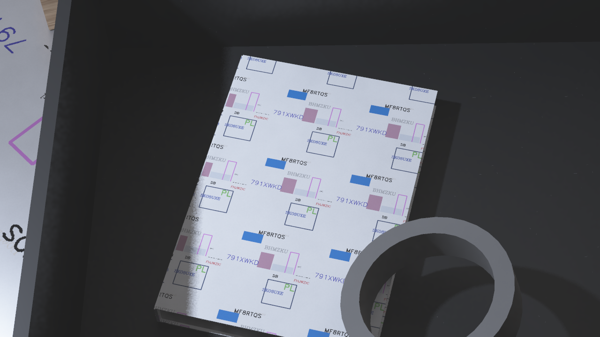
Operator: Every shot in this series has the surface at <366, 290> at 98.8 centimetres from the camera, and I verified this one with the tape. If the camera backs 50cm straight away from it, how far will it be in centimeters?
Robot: 148.8cm
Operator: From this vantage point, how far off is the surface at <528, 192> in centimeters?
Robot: 108.3cm
